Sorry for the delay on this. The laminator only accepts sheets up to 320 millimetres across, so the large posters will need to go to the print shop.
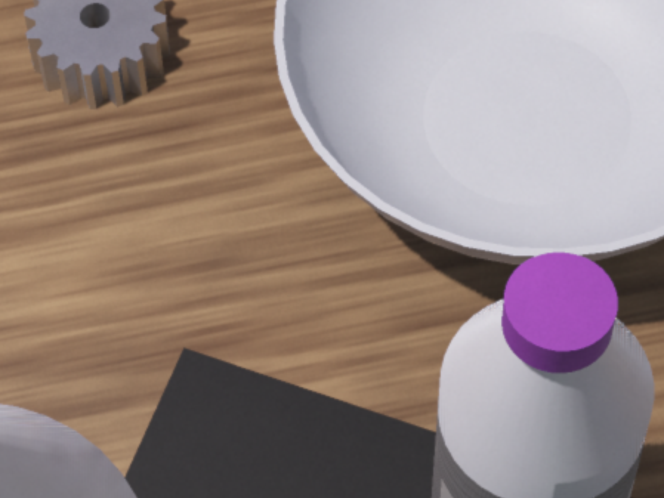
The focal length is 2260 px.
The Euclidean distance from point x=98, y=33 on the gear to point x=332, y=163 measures 123 millimetres.
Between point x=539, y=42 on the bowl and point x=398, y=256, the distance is 104 millimetres.
